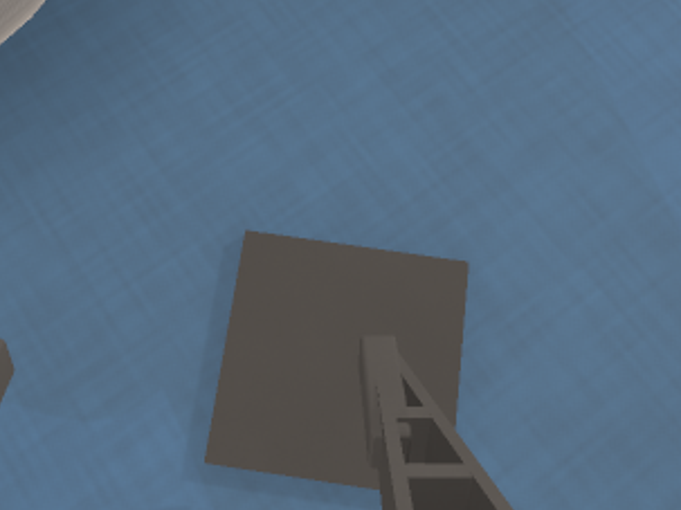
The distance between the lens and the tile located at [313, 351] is 0.165 m.
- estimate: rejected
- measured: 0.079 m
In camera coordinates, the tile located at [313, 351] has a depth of 0.079 m.
